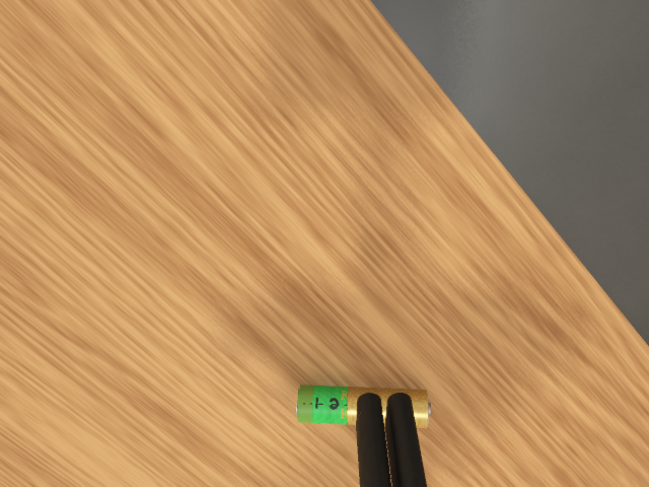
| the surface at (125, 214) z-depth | 19.3 cm |
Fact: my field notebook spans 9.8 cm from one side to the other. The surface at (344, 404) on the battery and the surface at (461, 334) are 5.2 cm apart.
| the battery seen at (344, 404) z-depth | 20.5 cm |
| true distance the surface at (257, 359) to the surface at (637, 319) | 14.3 cm |
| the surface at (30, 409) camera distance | 23.9 cm |
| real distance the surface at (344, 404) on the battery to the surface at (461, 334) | 5.2 cm |
